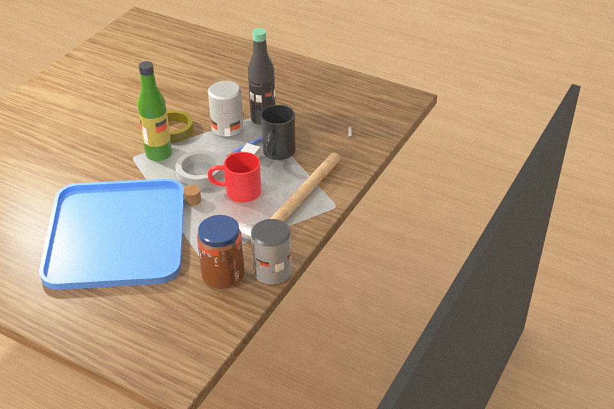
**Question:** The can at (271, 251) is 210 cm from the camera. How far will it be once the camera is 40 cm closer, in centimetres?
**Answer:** 170 cm.

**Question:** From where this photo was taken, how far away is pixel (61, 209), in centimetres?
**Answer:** About 239 cm.

